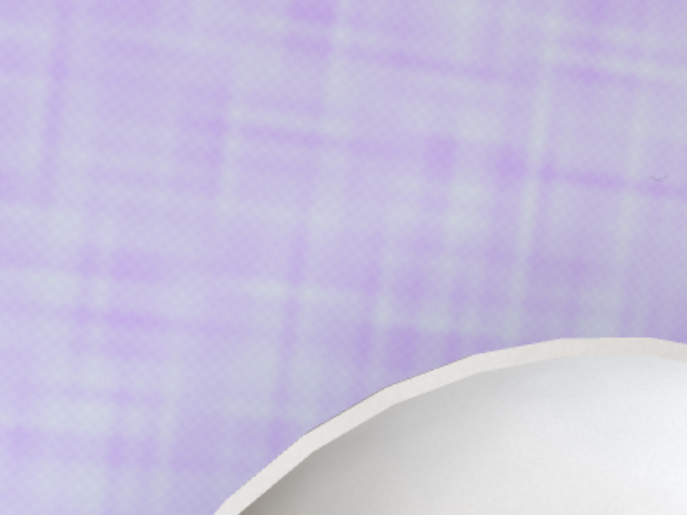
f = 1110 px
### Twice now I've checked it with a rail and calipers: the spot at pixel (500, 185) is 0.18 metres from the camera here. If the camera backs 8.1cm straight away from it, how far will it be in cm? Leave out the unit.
26.1

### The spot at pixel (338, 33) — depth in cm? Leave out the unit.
17.7

